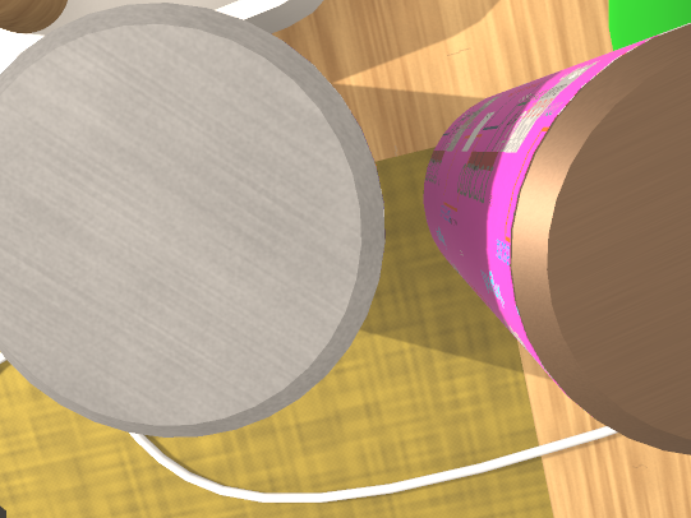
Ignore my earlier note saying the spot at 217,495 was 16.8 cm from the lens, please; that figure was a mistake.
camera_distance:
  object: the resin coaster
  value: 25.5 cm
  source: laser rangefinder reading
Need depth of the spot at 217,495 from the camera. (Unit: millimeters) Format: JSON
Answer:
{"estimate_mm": 231}
